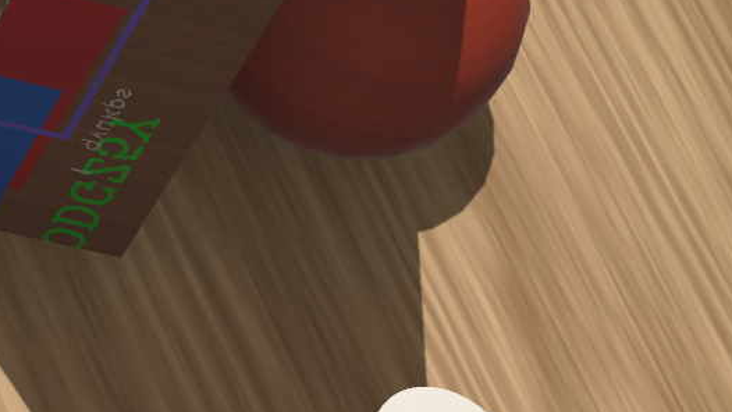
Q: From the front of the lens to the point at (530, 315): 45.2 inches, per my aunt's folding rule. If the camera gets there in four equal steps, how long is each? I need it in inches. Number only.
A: 11.3
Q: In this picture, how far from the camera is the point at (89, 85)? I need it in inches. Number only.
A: 41
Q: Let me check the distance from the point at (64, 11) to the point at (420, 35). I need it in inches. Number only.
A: 4.5
